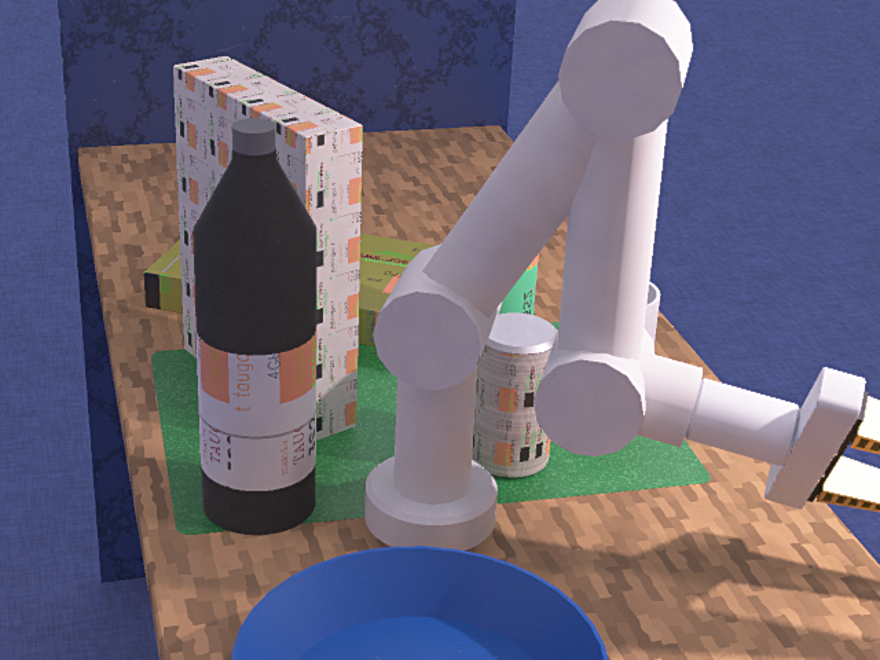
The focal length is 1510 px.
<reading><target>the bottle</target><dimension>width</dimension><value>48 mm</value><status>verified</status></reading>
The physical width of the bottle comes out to 48 mm.
